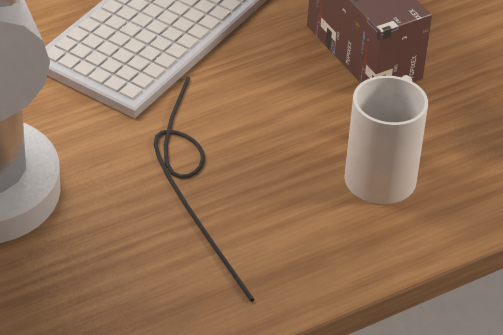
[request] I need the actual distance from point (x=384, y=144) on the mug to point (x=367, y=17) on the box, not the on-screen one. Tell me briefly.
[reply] About 0.6 feet.
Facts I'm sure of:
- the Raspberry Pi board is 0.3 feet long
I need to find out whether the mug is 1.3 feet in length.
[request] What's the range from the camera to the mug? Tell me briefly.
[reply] 5 feet.
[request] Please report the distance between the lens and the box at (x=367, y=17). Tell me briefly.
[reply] About 5.4 feet from the camera.
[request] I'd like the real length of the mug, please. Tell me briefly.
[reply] 0.4 feet or so.
